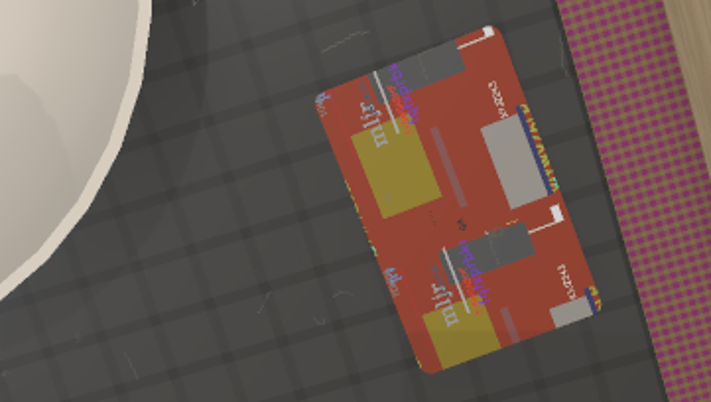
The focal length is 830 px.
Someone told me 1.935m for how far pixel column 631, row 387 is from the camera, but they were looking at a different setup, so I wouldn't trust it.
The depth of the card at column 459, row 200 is 0.233m.
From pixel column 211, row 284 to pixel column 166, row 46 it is 0.069m.
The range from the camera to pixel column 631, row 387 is 0.244m.
